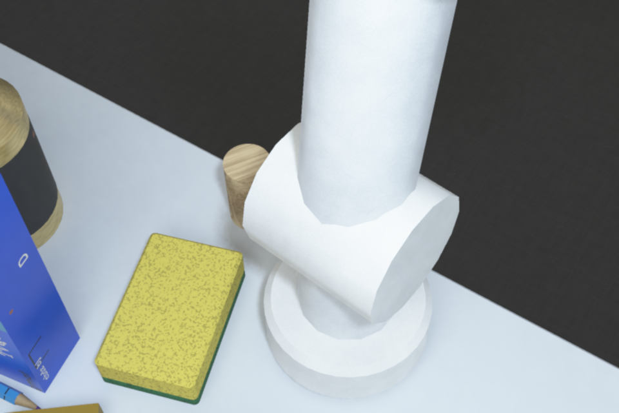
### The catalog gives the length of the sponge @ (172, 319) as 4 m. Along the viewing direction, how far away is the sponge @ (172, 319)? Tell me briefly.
The depth is 19 in.

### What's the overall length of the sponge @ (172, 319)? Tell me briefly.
About 4 in, going by the photo. Is 4 m a typo?

